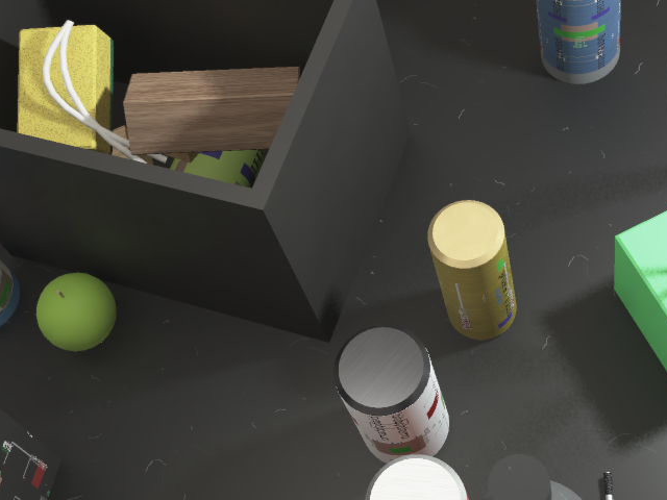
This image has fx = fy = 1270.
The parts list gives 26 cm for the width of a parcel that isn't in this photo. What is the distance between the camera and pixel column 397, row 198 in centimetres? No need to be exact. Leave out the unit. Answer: 105
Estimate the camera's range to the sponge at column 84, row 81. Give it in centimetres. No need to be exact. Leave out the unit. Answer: 96
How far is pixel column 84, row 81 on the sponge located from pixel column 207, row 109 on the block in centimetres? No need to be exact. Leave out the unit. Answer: 10
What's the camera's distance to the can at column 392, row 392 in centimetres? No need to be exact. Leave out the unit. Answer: 85
